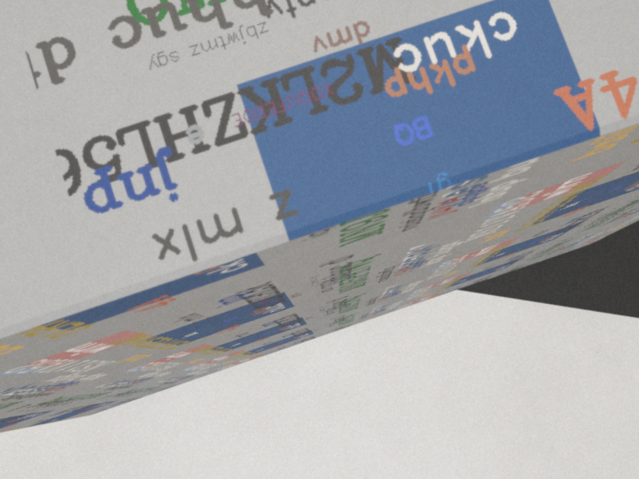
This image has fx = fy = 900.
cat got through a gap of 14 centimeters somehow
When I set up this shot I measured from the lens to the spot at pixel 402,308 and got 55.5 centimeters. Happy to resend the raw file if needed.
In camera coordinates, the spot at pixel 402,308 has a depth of 55.5 centimeters.
